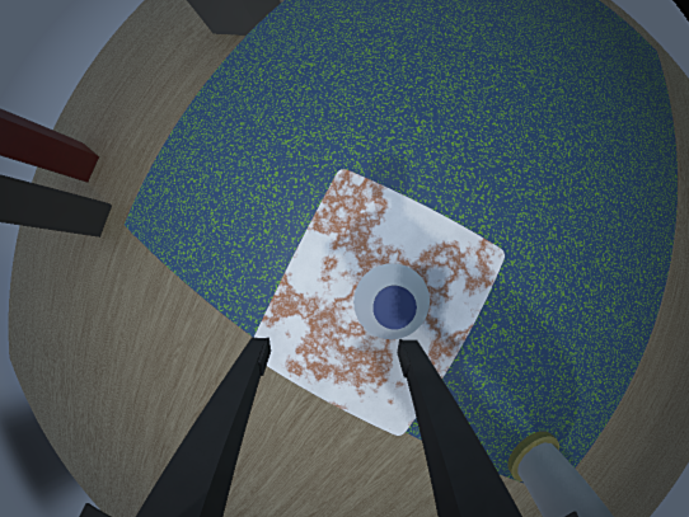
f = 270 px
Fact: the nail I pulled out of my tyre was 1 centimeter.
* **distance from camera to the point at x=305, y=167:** 36 centimeters
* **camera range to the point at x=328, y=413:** 111.3 centimeters
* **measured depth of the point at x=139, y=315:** 129.5 centimeters
